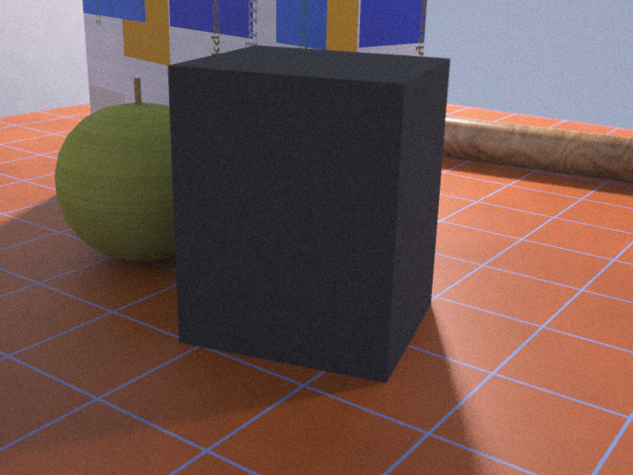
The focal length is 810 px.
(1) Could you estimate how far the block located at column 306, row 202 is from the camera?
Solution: 22.7 centimeters
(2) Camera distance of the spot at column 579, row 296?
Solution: 30.1 centimeters
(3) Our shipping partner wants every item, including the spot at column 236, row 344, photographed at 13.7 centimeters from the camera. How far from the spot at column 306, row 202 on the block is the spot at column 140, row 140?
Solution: 9.3 centimeters
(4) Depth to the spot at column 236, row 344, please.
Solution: 25 centimeters
